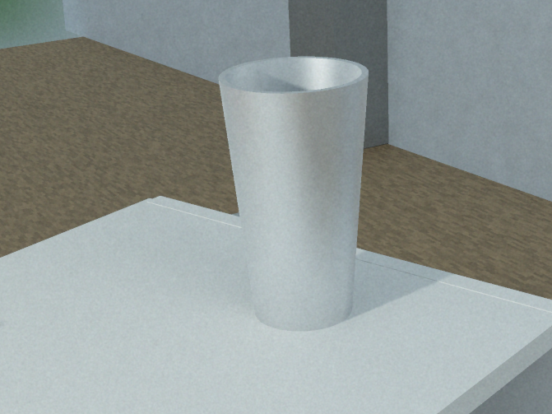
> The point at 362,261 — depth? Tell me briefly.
Looks like 610 millimeters.
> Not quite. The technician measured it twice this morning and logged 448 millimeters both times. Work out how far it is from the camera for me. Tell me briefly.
Depth: 448 millimeters.
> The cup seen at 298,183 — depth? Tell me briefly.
It's 371 millimeters away.
